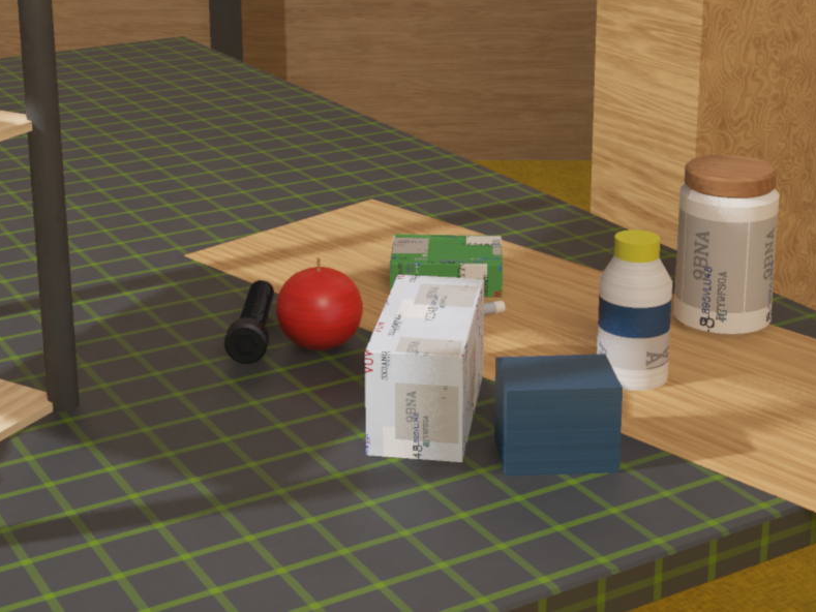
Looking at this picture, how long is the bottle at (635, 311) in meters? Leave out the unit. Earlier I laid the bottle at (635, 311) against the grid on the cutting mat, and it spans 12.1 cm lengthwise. 0.121
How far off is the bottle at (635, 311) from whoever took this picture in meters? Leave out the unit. 1.132
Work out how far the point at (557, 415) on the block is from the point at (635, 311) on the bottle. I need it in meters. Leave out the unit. 0.151
